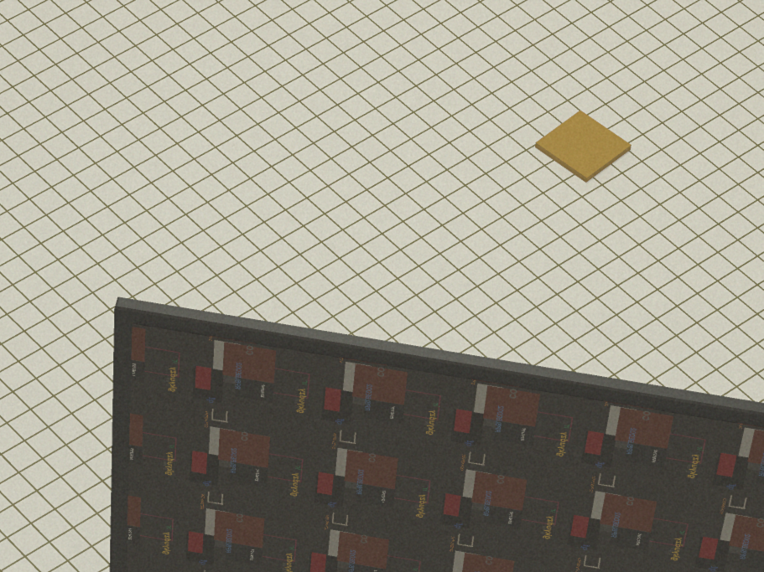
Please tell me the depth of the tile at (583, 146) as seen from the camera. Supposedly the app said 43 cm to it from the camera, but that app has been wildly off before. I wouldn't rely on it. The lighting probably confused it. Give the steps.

Physical span ≈ 4.6 cm
Endpoints: (556, 127), (610, 164)
Span in the image = √((610 - 556)² + (164 - 127)²) = 65 px
Focal length ≈ 3580 px
Distance from the camera = focal length · physical span / span in the image = 3580 · 4.6 / 65 = 253.4 cm
